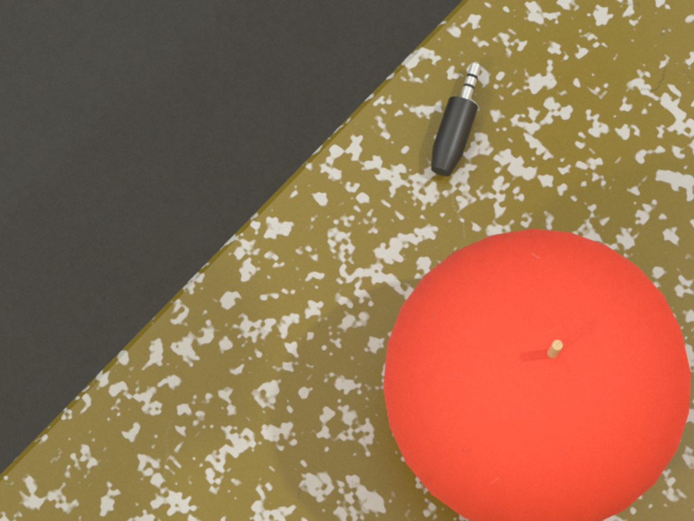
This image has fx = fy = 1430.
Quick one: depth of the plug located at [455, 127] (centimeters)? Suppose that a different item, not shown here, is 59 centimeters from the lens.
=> About 44.3 cm.
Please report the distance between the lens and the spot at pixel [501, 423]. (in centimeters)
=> About 35.6 cm from the camera.
